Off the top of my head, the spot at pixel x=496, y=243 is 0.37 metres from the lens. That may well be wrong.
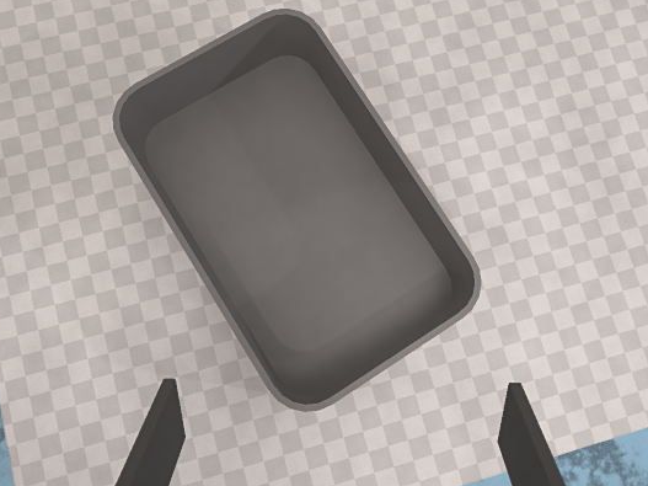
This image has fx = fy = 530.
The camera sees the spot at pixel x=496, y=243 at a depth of 0.393 metres.
